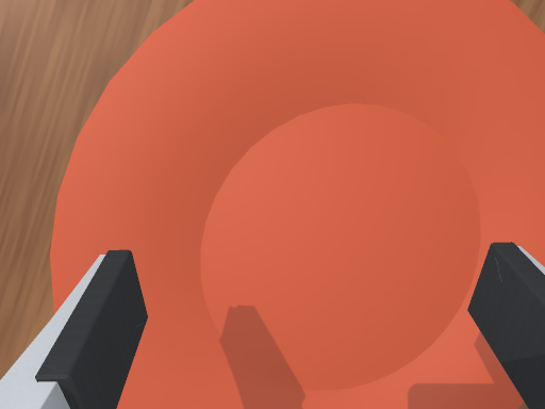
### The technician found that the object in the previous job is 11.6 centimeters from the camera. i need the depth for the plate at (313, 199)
About 13.8 centimeters

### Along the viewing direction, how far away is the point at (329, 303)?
About 14.8 centimeters

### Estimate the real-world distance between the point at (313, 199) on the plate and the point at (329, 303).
About 4.2 centimeters

